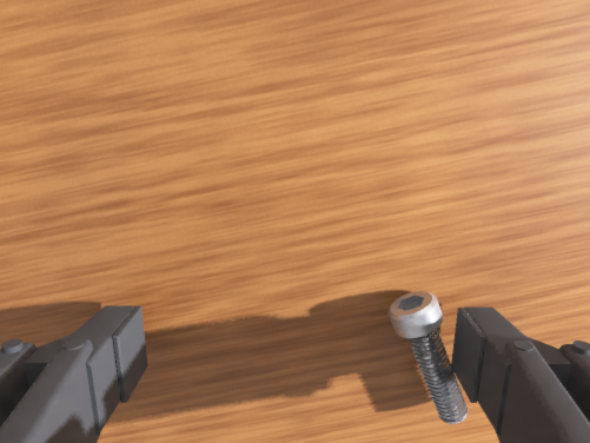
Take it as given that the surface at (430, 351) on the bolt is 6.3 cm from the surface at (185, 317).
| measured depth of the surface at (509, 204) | 11.1 cm. |
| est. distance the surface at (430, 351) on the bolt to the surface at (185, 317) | 6.3 cm. |
